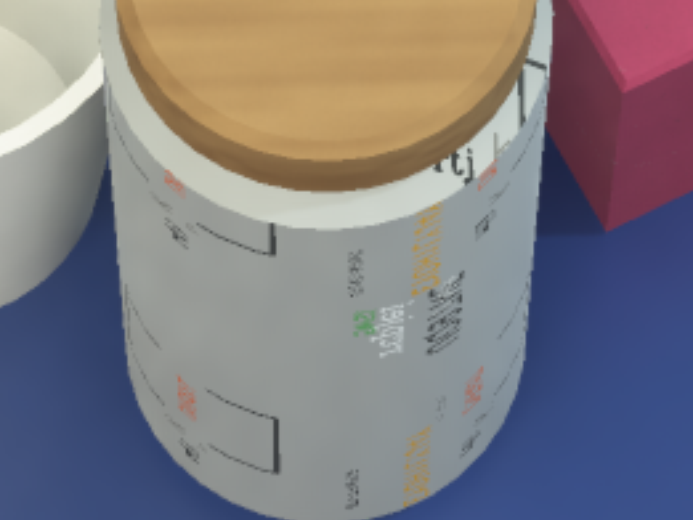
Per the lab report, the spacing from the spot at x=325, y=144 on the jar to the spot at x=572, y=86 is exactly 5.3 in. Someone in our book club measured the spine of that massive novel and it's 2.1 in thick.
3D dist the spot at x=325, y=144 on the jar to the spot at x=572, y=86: 5.3 in
